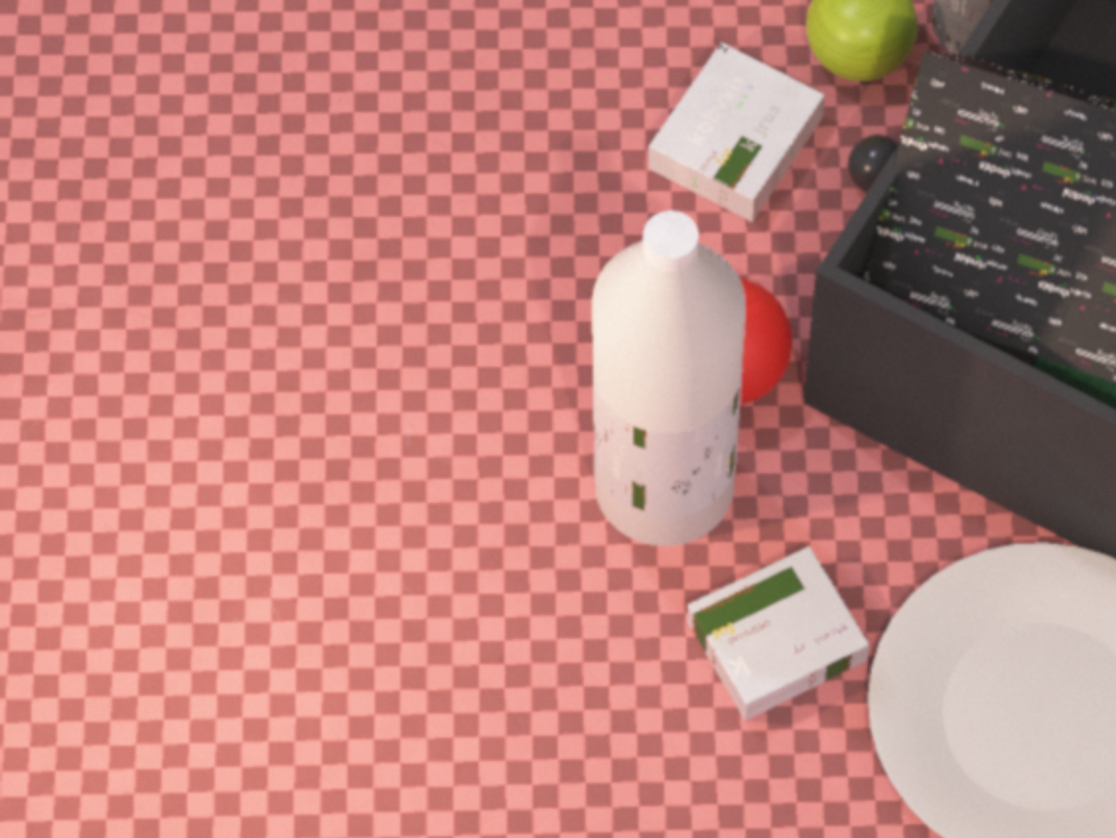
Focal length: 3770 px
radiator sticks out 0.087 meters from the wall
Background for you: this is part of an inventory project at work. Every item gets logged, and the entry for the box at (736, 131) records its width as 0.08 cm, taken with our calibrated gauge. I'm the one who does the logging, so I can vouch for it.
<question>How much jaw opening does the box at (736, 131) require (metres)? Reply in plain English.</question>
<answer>I think there's been a mix-up: it looks like 0.08 meters, not 0.08 cm.</answer>
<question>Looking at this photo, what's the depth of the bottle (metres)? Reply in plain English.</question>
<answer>The depth is 2.16 meters.</answer>
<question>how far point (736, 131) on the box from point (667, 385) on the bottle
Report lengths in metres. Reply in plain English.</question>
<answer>Around 0.34 meters.</answer>
